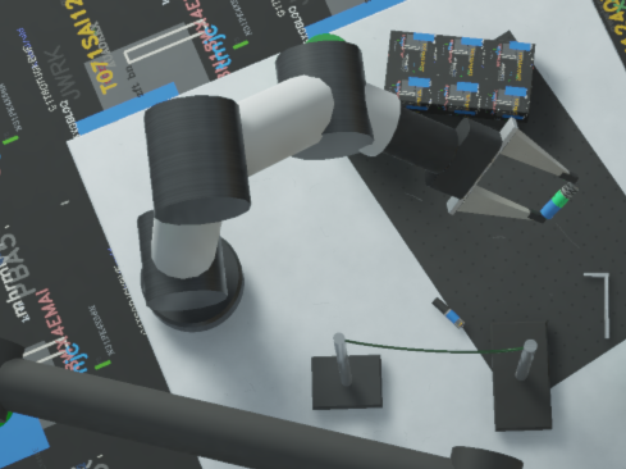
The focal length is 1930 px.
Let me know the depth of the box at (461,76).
224 cm.
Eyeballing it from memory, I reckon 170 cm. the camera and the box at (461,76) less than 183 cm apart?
no
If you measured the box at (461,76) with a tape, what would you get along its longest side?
I'd put the box at (461,76) at 17 cm.
